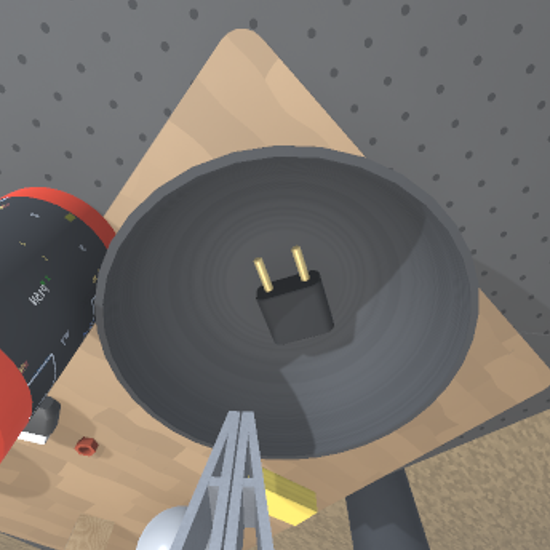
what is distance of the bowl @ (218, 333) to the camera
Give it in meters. 0.208 metres
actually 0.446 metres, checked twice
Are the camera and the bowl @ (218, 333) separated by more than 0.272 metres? yep
